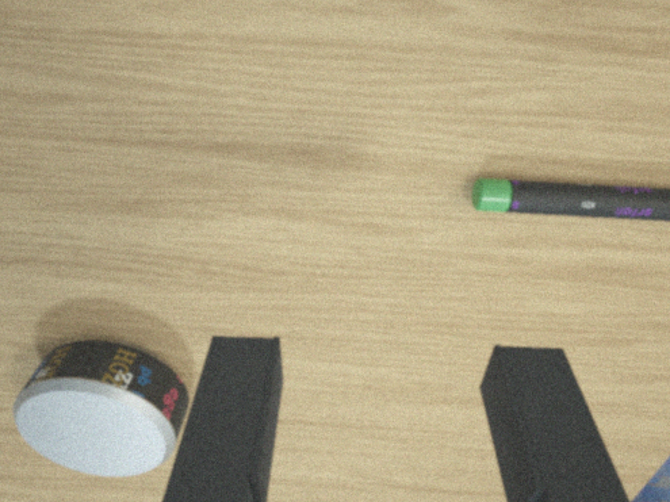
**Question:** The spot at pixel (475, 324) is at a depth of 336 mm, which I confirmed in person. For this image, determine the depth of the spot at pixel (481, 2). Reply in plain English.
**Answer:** The camera is separated from the spot at pixel (481, 2) by 218 mm.

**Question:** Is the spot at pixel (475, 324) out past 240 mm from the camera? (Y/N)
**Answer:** Y

